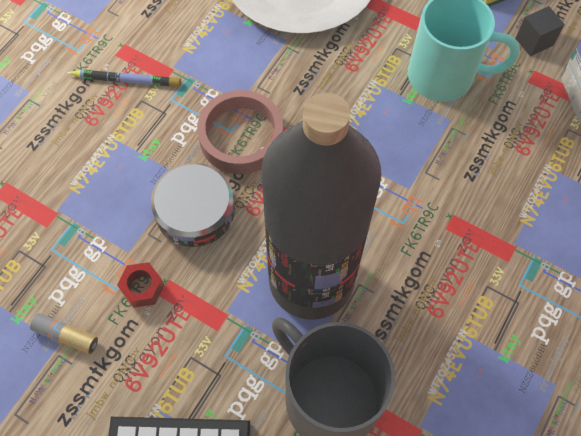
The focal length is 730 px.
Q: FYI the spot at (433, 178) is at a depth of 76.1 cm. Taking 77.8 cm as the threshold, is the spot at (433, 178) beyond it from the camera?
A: No
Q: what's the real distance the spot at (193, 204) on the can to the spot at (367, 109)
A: 22.6 cm
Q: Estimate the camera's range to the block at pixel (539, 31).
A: 79.5 cm
